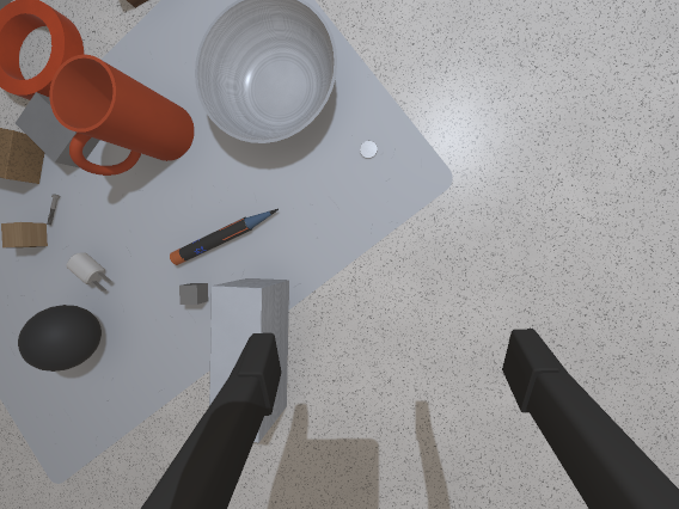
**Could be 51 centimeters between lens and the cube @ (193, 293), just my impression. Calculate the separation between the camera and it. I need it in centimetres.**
39.1 centimeters from the camera.

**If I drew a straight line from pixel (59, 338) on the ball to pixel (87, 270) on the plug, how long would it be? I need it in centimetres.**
roughly 7.8 centimeters

